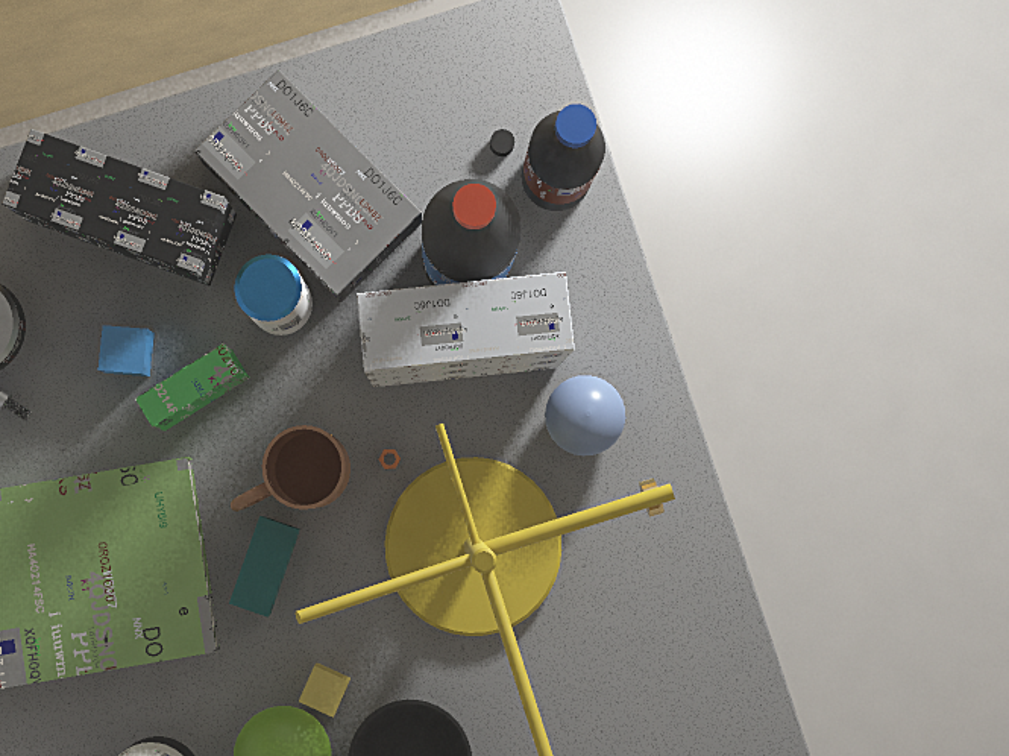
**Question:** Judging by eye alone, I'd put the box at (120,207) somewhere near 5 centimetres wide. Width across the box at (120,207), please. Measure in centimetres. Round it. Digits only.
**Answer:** 7

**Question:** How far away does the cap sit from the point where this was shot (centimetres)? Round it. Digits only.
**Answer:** 158

